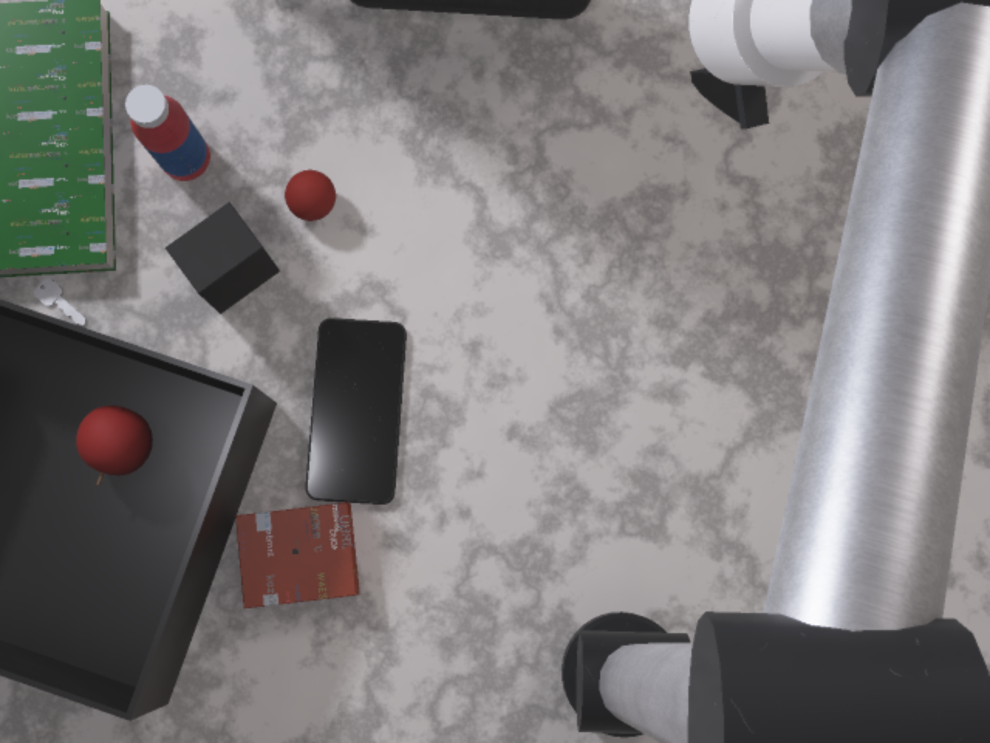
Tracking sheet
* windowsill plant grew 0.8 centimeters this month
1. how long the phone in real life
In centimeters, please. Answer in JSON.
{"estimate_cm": 15.2}
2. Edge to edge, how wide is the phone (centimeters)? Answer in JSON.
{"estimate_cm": 7.2}
